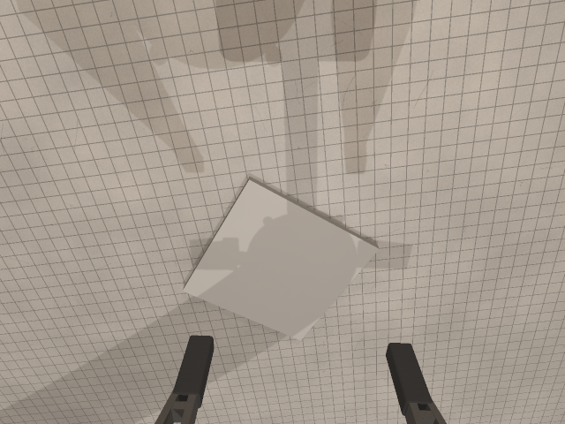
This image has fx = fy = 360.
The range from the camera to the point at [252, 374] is 0.254 m.
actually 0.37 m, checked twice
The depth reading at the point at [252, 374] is 0.37 m.
